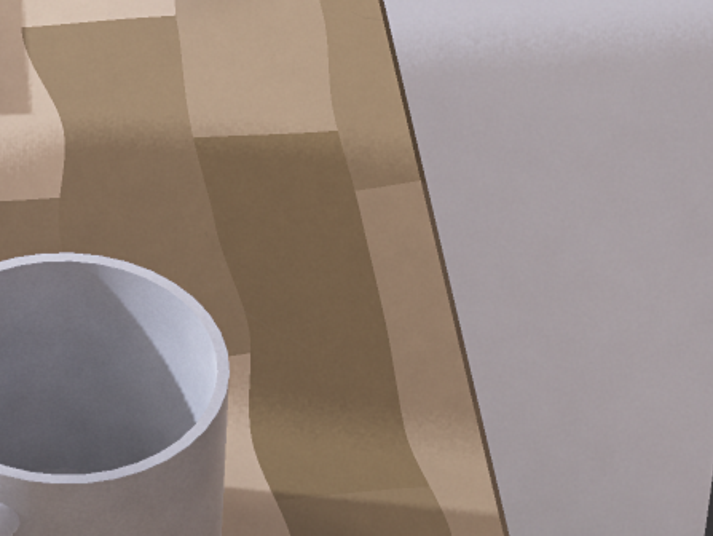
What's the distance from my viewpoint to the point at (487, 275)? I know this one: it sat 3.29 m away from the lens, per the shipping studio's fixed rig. 3.29 m.
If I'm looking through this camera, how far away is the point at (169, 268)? 1.82 m.
